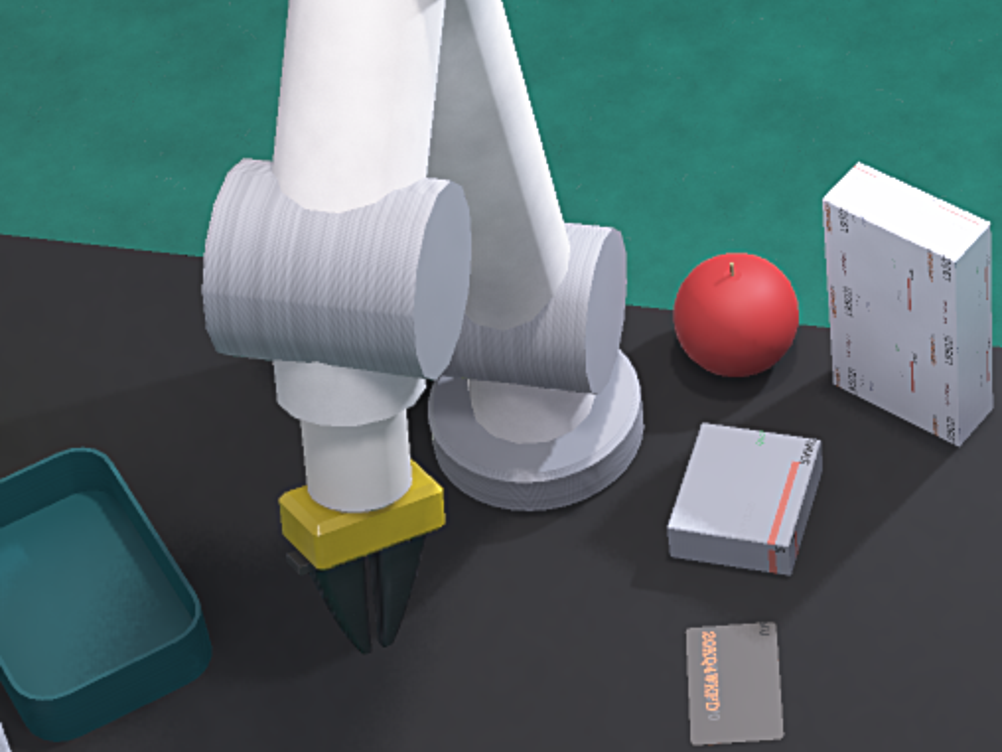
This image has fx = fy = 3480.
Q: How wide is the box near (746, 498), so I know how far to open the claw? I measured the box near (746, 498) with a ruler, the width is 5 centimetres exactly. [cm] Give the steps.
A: Real span = 5.0 cm (given)
So the width is 5.0 cm.
